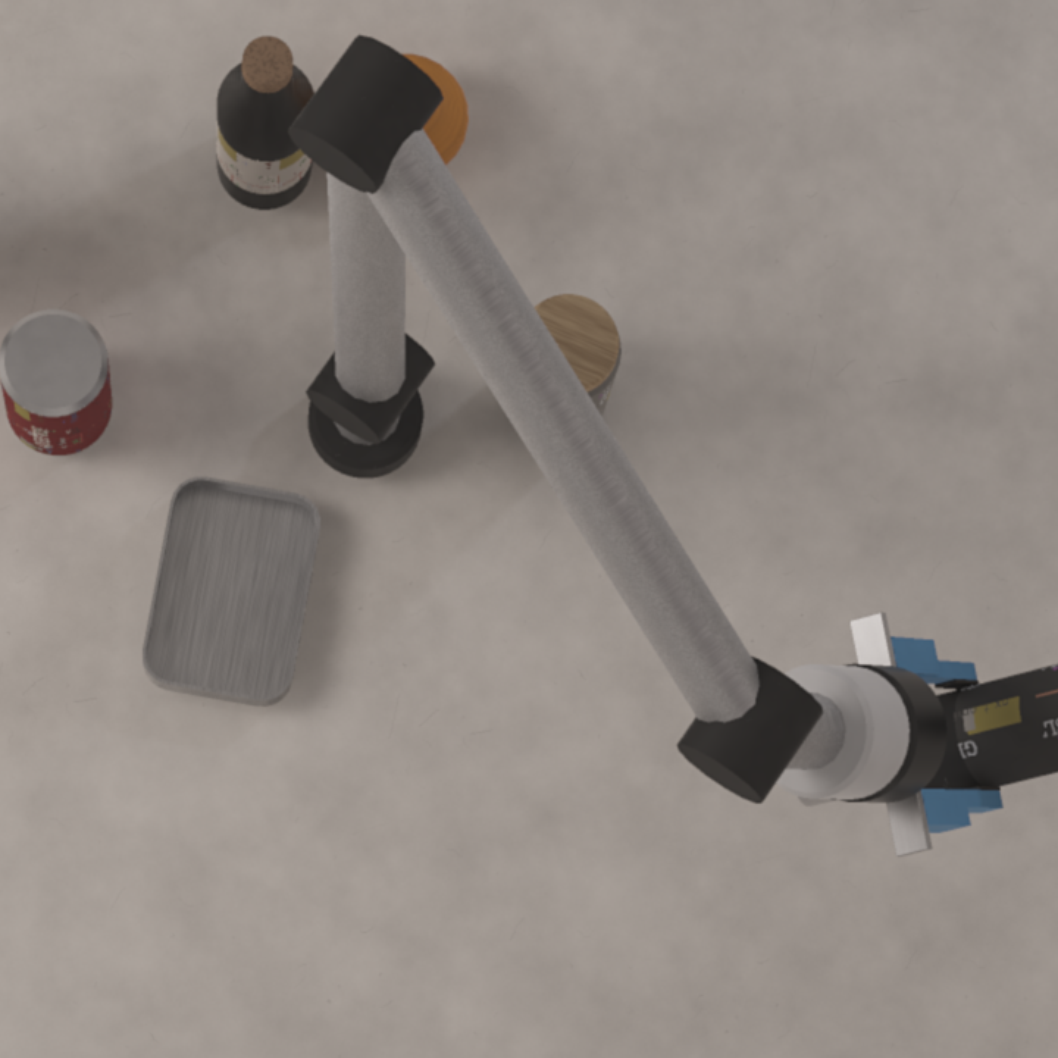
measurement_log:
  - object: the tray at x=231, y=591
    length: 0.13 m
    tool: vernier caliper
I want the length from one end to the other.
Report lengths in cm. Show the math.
Real size = 13.0 cm (as stated)
There's nothing to calculate: the length is 13.0 cm.
